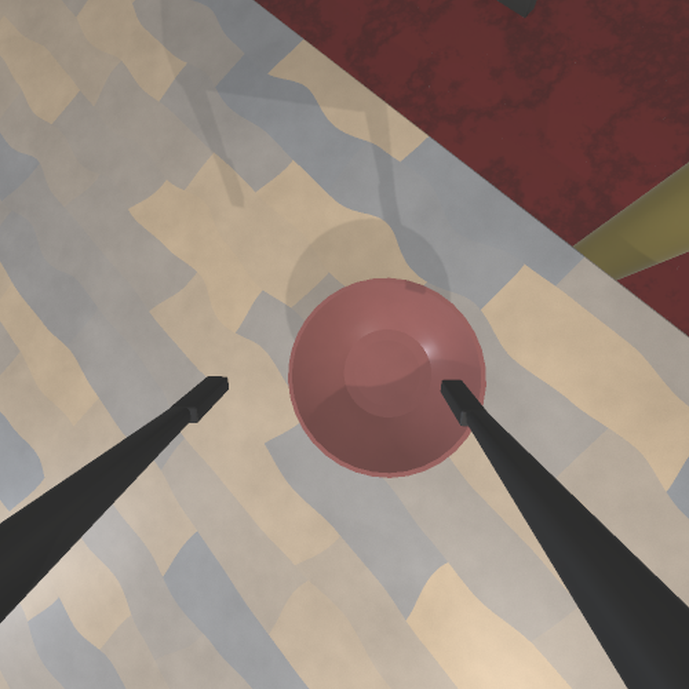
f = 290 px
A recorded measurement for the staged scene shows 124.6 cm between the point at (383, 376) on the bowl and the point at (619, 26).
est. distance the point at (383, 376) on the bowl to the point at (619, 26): 124.6 cm
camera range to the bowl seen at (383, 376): 19.2 cm
